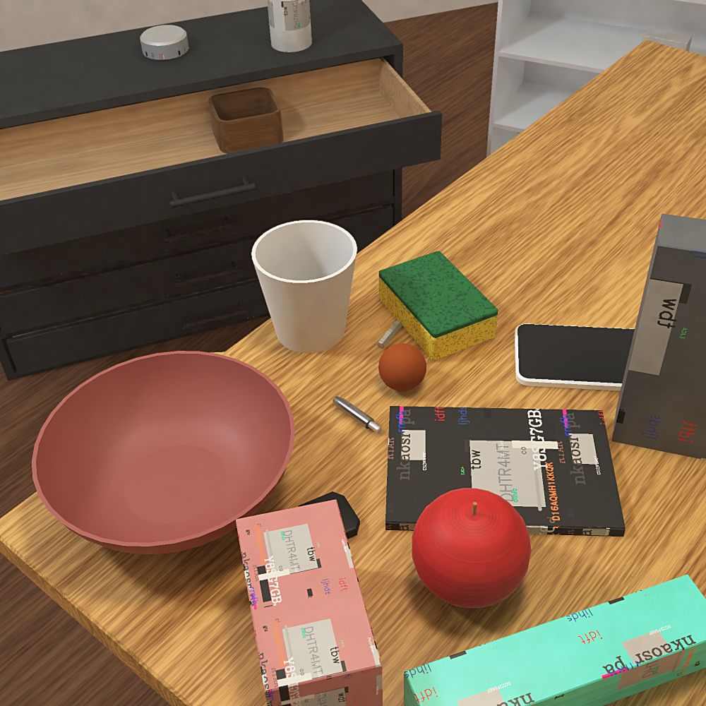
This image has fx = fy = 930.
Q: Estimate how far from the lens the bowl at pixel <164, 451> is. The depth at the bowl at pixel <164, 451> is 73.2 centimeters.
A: The stated value is 73.2 centimeters.
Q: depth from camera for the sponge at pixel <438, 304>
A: The depth is 81 centimeters.
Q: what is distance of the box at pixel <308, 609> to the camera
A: 54.4 centimeters.
